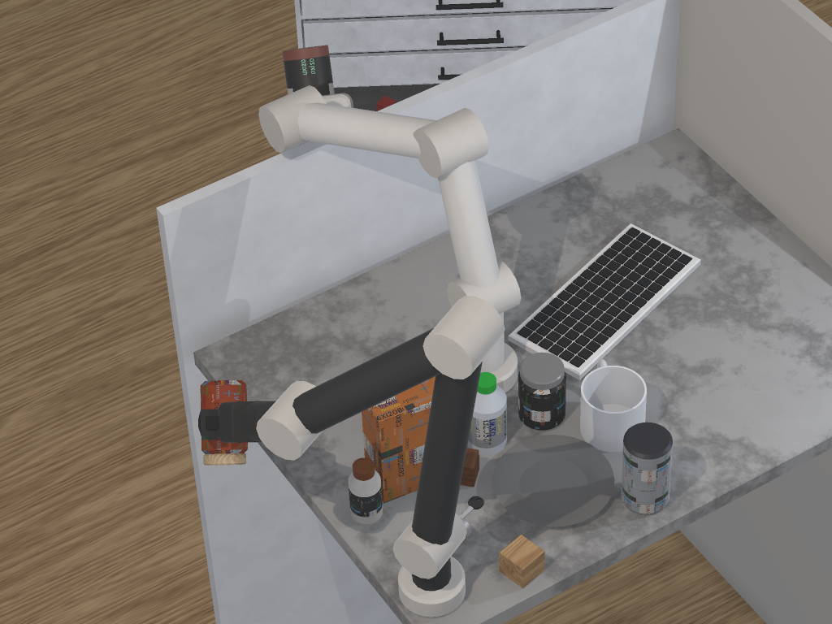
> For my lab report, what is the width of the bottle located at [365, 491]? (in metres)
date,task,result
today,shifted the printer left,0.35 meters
0.04 meters
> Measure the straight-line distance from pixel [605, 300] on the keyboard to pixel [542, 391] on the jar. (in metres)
0.27 meters
